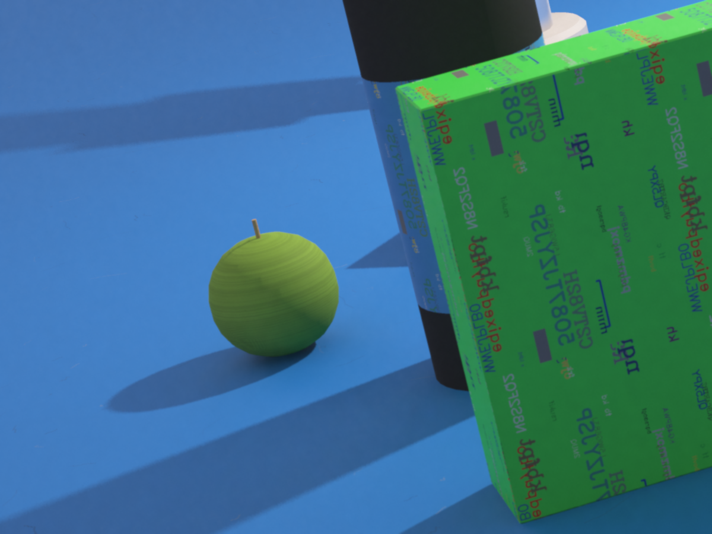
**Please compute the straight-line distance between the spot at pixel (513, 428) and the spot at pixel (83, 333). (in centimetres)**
48.4

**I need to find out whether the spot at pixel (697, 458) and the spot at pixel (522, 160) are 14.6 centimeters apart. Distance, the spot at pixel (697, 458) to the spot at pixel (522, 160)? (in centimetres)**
14.9

